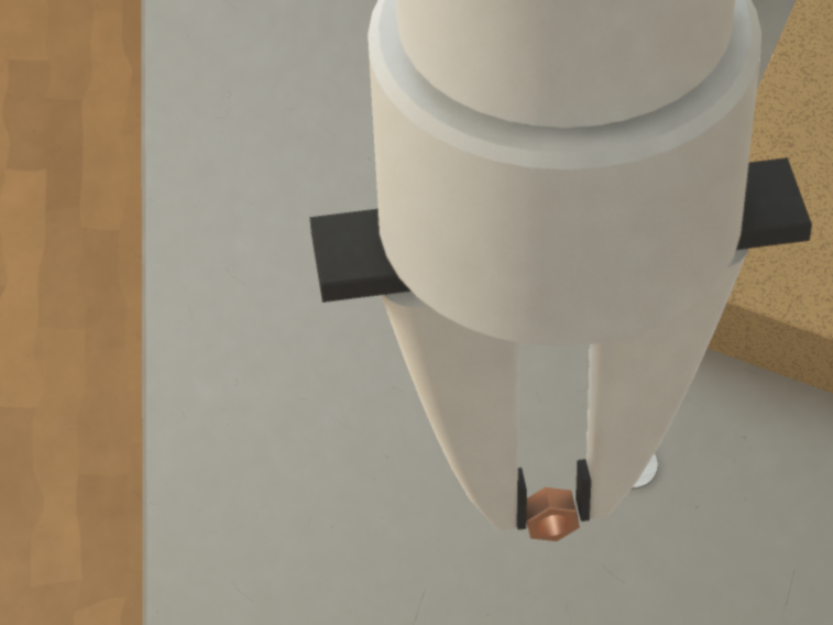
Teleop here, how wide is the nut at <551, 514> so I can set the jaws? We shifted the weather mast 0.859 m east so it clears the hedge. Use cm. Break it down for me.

Depth ≈ 56.3 cm
Edge pixels: (527, 514), (577, 514)
Size in pixels = 577 − 527 = 50 px
Focal length ≈ 2250 px
Real size = depth × size in pixels / focal length = 56.3 × 50 / 2250 = 1.3 cm
